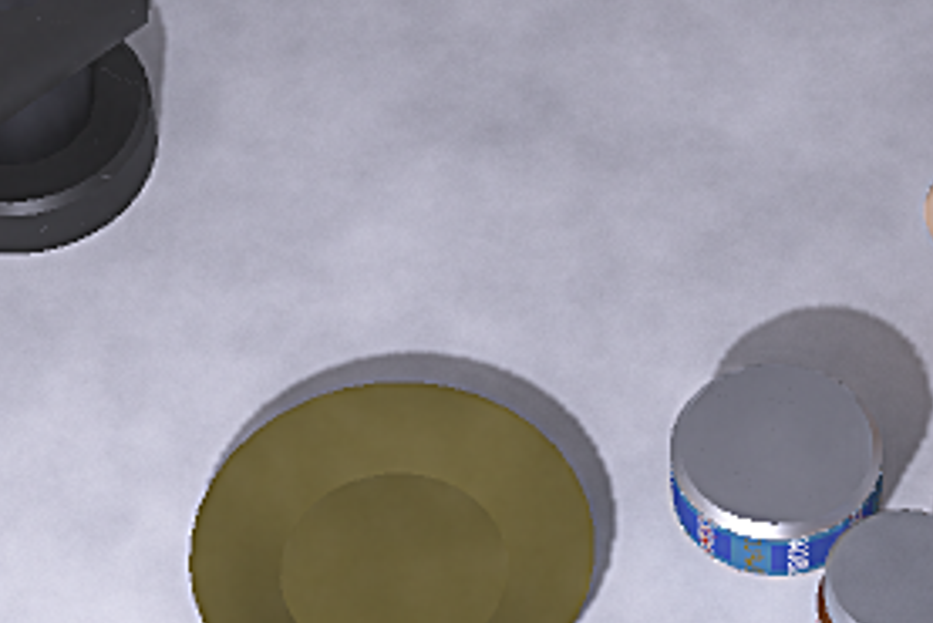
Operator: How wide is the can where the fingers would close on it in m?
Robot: 0.08
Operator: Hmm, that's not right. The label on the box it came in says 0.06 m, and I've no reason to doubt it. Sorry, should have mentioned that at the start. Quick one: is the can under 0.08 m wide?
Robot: Yes.
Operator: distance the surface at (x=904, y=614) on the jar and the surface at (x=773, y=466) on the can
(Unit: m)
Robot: 0.1
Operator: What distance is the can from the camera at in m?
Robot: 1.26
